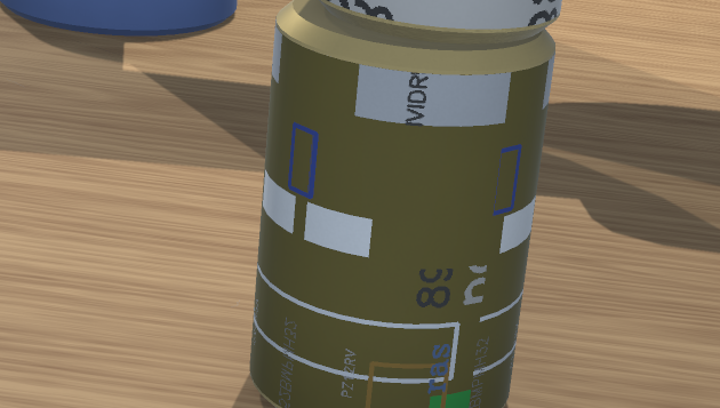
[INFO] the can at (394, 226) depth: 42.9 centimetres
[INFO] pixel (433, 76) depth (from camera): 41.5 centimetres
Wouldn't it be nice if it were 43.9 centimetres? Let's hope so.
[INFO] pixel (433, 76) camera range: 41.5 centimetres
